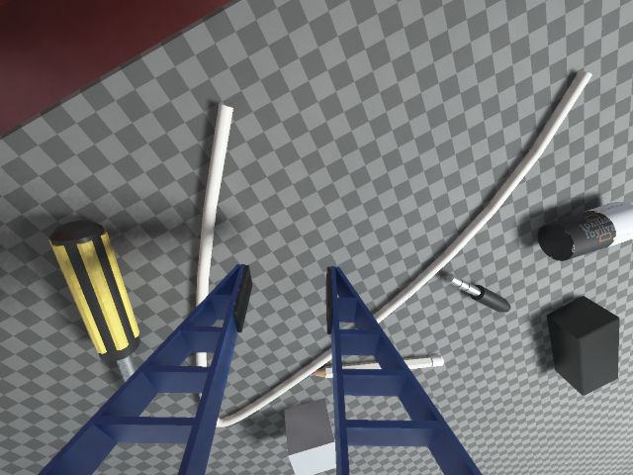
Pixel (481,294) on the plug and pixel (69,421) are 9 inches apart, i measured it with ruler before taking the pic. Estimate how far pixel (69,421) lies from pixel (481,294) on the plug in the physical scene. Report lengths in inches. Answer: 9 inches.
